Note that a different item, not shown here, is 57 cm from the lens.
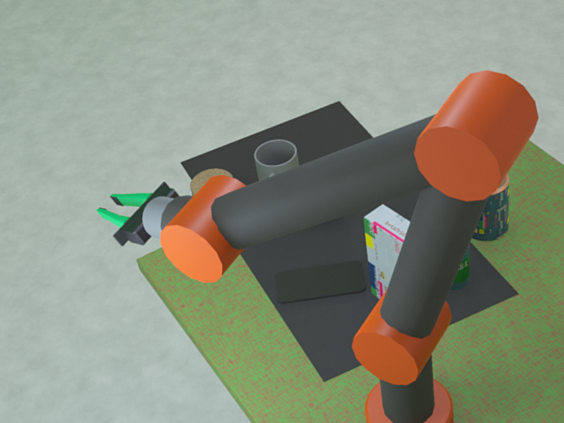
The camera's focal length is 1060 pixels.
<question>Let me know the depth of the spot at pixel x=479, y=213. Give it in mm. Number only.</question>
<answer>1162</answer>
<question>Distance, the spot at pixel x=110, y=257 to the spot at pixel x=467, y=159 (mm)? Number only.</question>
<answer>2011</answer>
